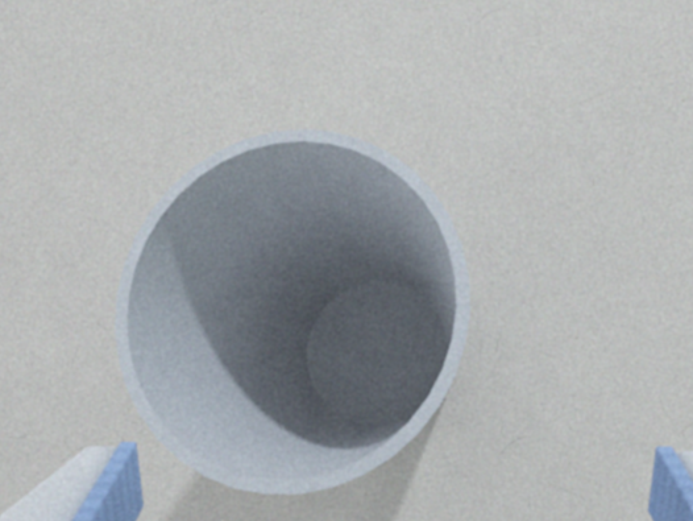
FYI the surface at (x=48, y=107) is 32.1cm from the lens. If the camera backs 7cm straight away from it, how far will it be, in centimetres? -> 39.1cm
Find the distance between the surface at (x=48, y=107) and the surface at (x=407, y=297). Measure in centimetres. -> 17.2cm
